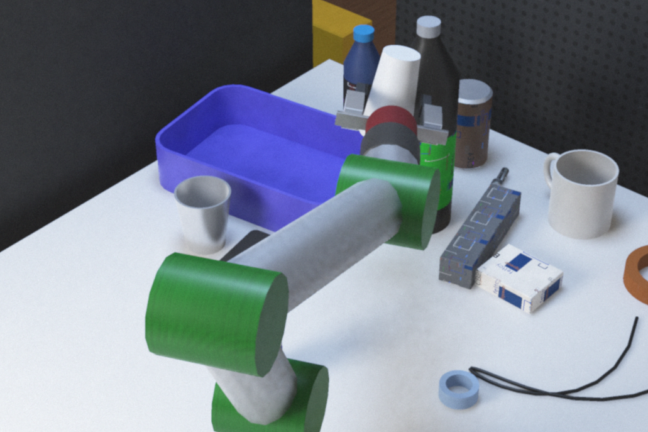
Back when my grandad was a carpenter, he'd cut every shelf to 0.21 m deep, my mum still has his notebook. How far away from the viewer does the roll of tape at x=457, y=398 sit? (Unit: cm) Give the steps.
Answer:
Physical span ≈ 4.6 cm
Opposite edges: (439, 388), (478, 391)
Apparent span = √((478 − 439)² + (391 − 388)²) = 39 px
Focal length ≈ 1310 px
Distance from the camera = focal length × physical span / apparent span = 1310 × 4.6 / 39 = 154.5 cm
